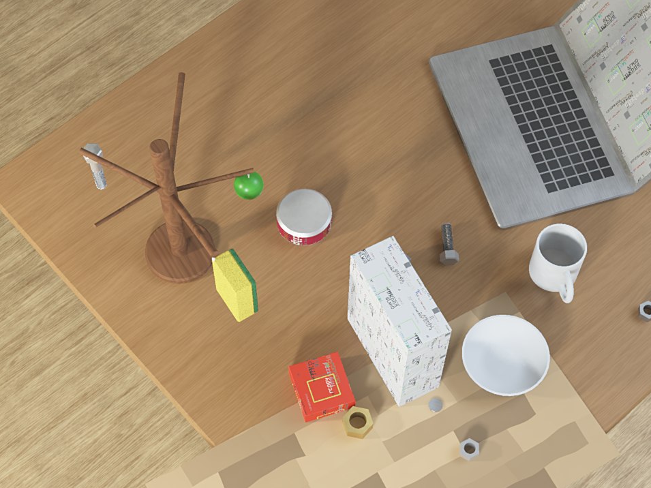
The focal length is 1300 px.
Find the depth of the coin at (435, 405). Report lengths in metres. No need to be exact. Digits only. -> 1.9
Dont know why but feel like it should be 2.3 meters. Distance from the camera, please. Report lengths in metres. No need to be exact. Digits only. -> 1.9
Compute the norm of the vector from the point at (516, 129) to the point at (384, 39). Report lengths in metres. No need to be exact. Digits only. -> 0.3
